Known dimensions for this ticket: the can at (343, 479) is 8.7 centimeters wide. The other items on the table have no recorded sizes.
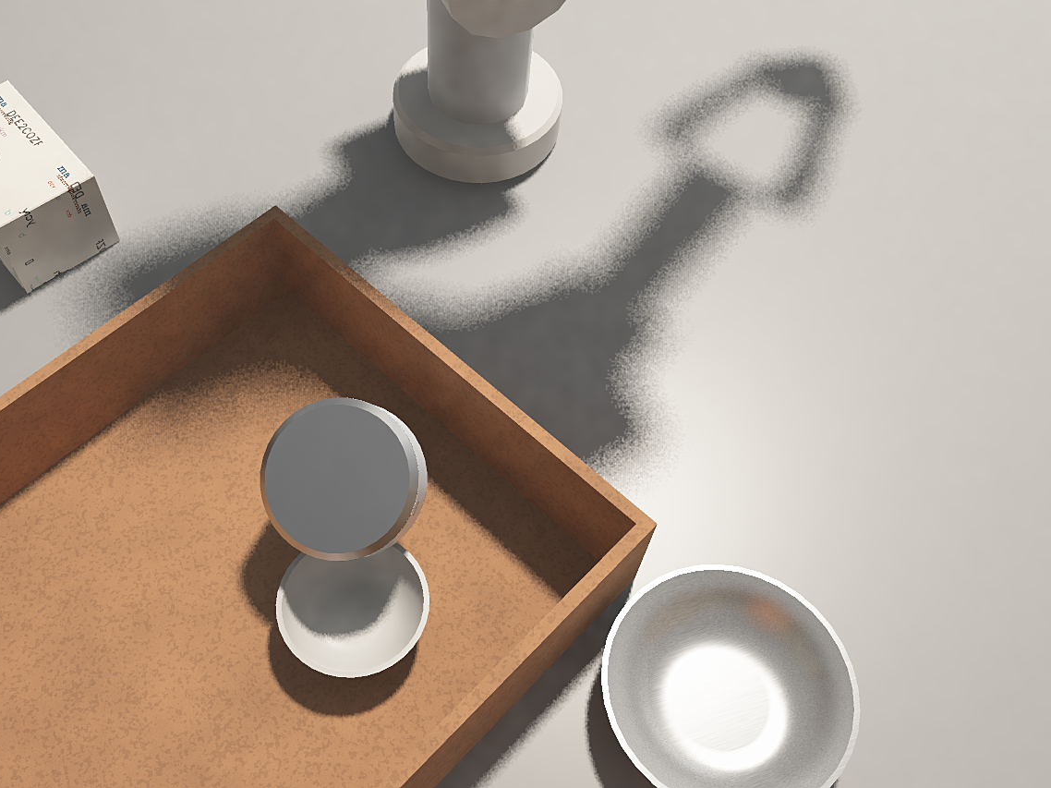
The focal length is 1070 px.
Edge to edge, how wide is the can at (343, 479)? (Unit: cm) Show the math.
True span = 8.7 cm (from the question)
Answer: 8.7 cm
